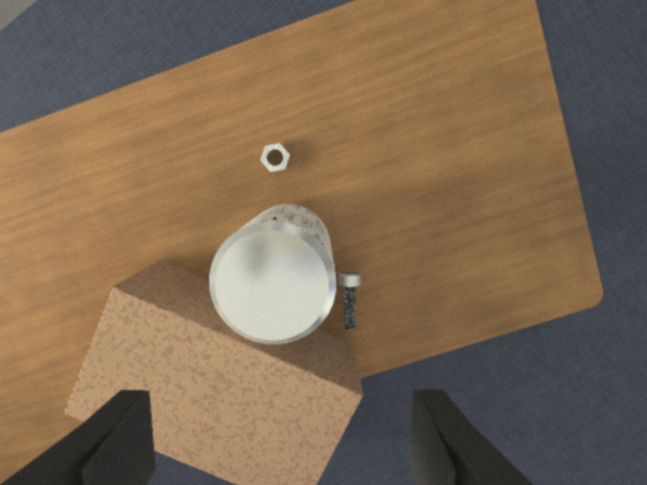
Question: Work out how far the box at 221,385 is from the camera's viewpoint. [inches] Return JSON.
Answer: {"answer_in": 10.5}

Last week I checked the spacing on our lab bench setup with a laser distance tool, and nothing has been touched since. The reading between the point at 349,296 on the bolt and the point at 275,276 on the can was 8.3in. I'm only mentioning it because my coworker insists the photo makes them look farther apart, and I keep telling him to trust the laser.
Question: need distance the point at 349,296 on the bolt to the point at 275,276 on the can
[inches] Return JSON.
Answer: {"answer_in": 8.3}

